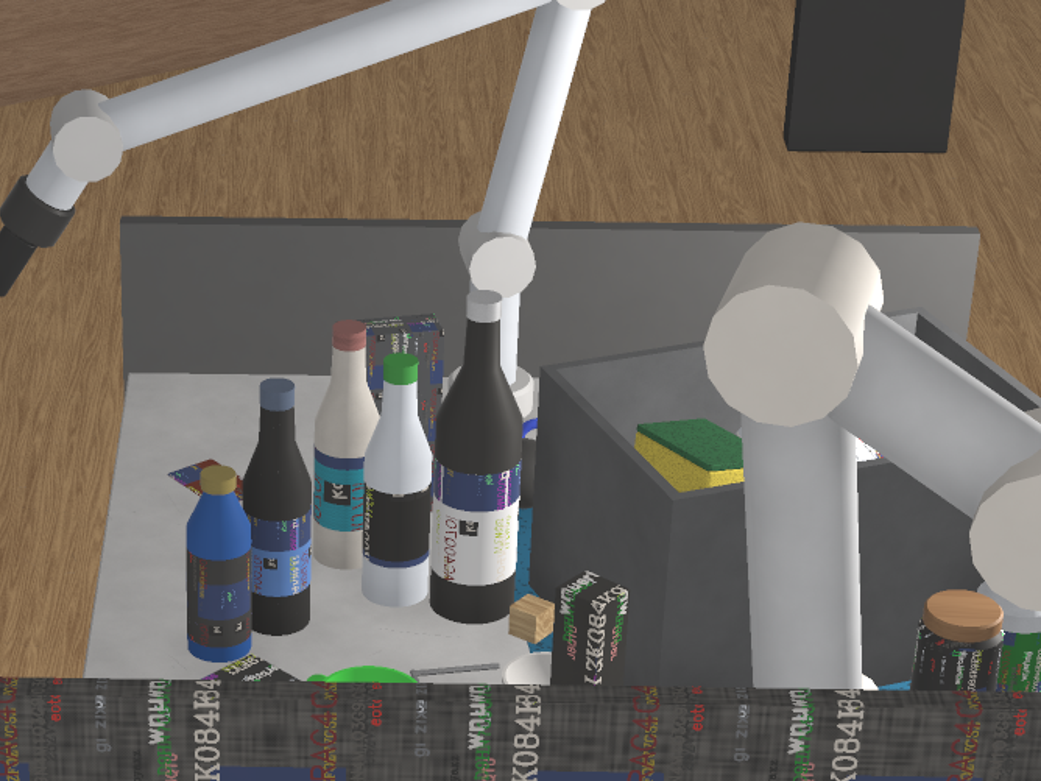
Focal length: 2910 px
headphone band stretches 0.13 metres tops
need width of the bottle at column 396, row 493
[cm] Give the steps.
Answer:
Depth ≈ 256.4 cm
Opposite edges: (363, 479), (430, 480)
Apparent span = √((430 - 363)² + (480 - 479)²) = 67 px
Physical span = depth × apparent span / focal length = 256.4 × 67 / 2910 = 5.9 cm
